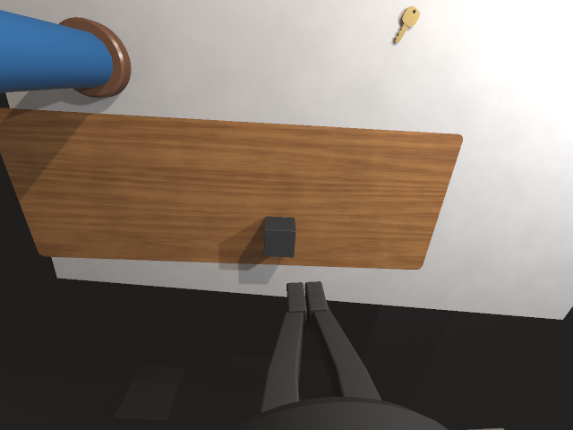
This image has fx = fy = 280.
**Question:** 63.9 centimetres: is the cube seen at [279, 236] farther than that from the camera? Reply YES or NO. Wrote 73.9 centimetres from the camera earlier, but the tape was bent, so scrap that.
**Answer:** NO

